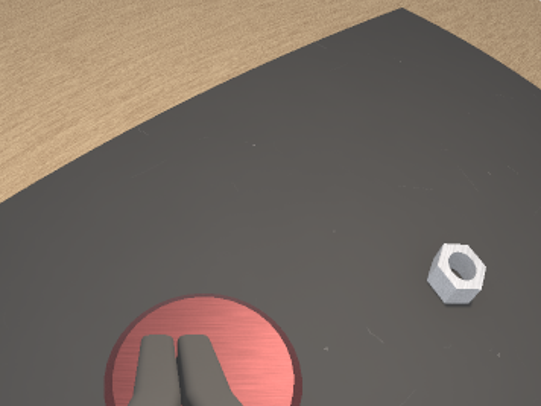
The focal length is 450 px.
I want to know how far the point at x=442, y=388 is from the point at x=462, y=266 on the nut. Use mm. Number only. 98
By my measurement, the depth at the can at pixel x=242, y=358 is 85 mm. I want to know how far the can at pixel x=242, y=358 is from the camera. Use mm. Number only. 85
